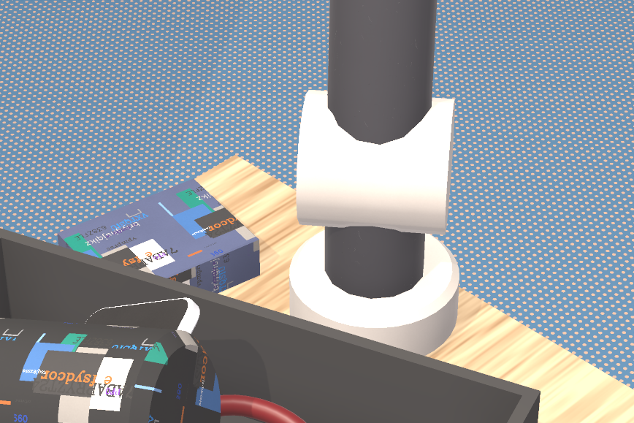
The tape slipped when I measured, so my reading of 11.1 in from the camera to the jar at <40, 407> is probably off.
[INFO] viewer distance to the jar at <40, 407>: 34.2 in.
